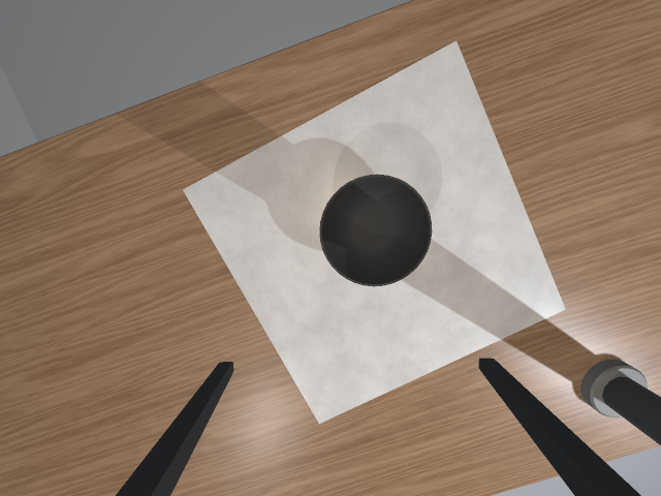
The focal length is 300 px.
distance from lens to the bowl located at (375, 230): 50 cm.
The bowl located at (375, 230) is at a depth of 50 cm.
